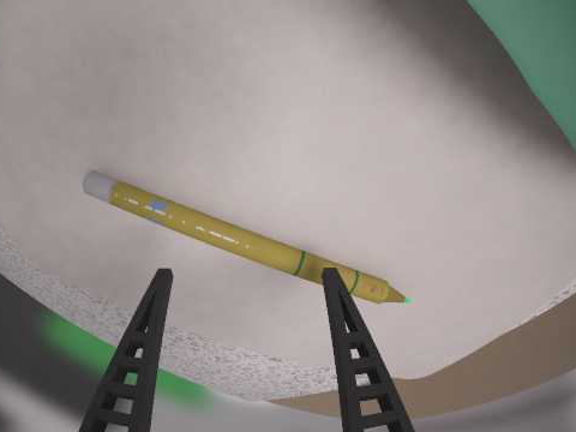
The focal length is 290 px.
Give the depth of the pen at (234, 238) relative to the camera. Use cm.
10.2 centimeters.

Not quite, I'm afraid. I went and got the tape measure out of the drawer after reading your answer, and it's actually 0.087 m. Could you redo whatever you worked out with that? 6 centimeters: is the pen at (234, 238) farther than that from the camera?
Yes.

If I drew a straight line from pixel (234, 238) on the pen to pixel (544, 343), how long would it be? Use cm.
236.1 centimeters.

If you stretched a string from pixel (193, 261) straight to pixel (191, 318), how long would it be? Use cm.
6.5 centimeters.

